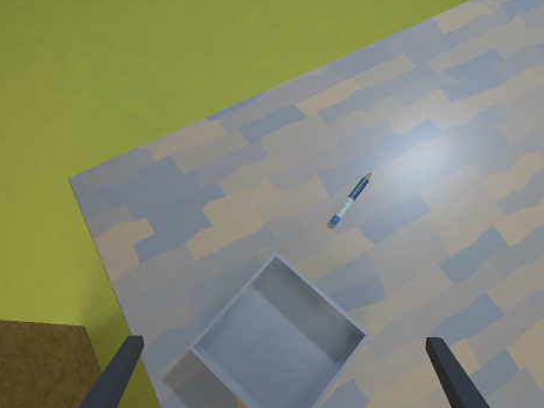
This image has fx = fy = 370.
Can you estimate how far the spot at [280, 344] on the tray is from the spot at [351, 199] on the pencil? That's roughly 20.6 cm.
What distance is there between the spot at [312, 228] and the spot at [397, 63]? Around 31.1 cm, point to point.
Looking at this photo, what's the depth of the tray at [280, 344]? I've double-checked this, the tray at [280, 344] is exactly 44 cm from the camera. It's 44 cm away.
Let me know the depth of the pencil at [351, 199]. It's 49.7 cm away.
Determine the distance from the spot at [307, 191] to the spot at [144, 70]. Straight line: 133 cm.
